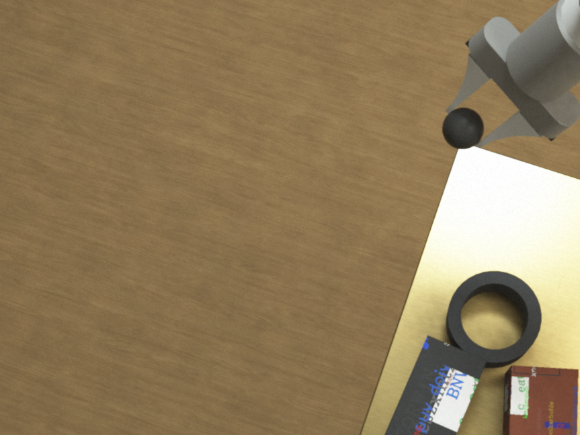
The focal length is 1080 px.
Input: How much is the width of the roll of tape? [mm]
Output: Maybe 104 mm.
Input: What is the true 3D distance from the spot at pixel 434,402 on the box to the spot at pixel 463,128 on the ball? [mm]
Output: 318 mm
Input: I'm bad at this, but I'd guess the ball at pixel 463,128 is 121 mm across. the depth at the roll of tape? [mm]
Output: I'd say 1241 mm.
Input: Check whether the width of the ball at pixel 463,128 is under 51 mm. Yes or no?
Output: yes
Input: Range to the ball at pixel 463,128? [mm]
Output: About 1012 mm from the camera.
